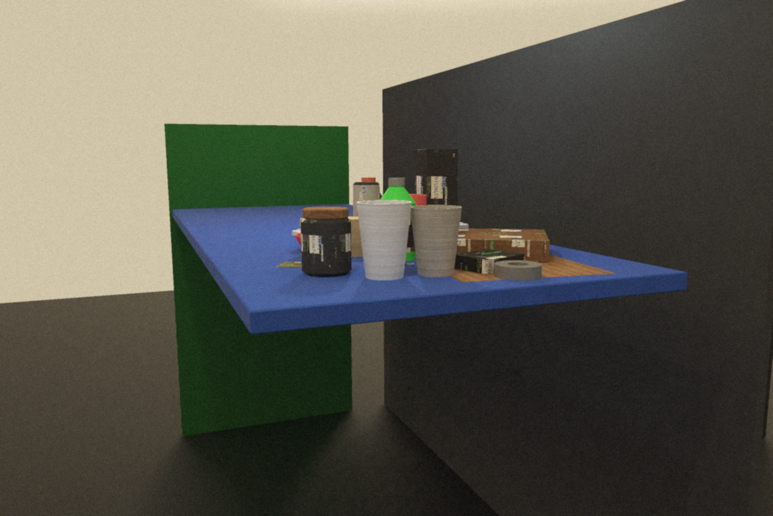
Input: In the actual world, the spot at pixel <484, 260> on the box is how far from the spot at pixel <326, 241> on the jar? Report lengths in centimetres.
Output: 24.5
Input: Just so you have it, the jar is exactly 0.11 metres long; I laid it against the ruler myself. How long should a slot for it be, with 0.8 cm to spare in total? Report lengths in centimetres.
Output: 11.8
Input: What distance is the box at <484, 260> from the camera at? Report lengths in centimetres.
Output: 102.2
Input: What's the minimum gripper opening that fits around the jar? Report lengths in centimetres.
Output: 7.8
